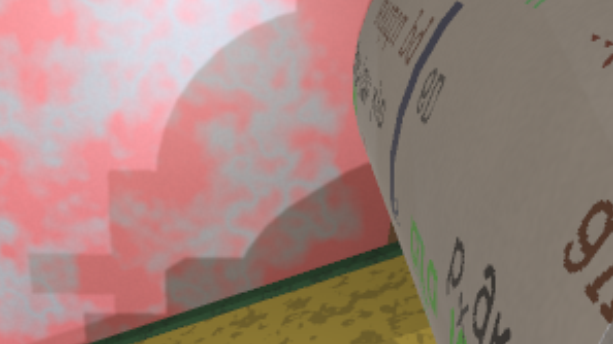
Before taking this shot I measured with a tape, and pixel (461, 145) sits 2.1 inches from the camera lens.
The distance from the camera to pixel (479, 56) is 2.3 inches.
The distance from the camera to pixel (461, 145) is 2.1 inches.
